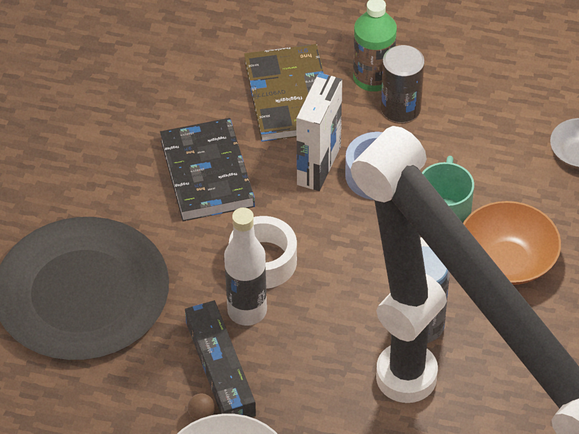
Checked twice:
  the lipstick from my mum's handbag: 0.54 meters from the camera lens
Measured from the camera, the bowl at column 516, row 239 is 2.98 meters away.
